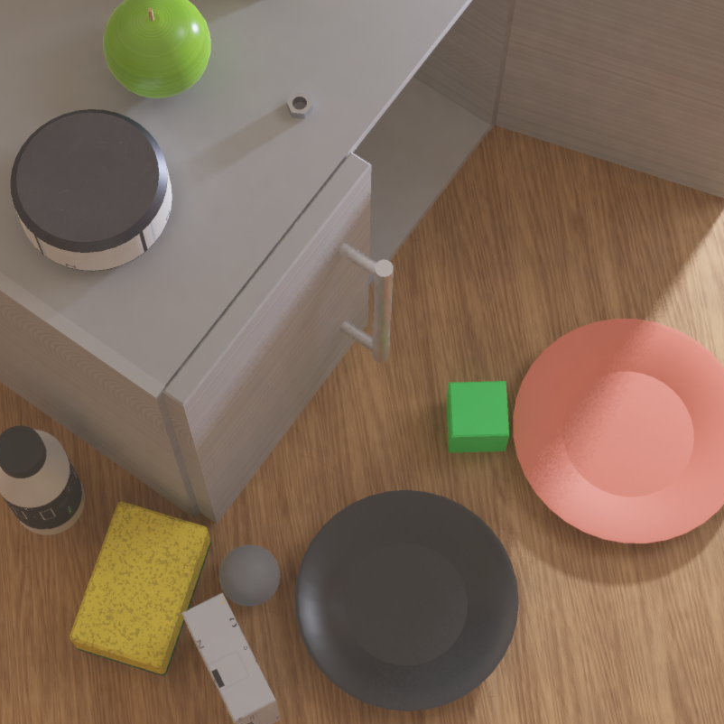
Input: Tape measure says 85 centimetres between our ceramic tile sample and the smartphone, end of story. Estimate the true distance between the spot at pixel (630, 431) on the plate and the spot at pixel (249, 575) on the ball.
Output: About 27.8 centimetres.
